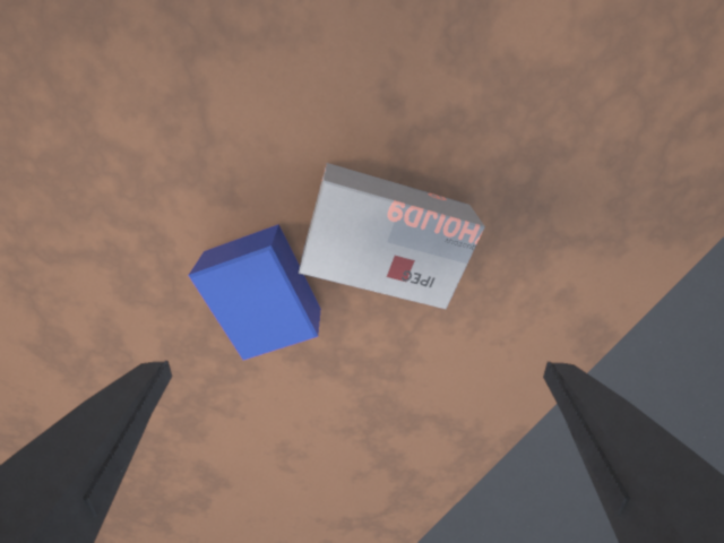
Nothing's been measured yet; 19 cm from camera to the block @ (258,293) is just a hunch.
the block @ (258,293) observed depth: 21.1 cm
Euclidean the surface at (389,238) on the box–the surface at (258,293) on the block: 6.9 cm
